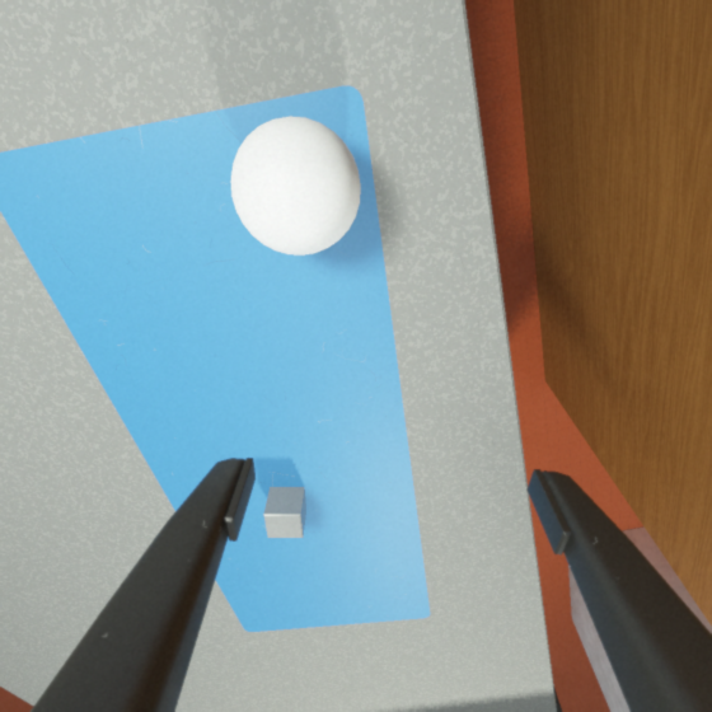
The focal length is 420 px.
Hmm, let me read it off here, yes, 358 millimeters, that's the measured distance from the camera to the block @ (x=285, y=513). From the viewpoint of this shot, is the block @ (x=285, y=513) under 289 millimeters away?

No.

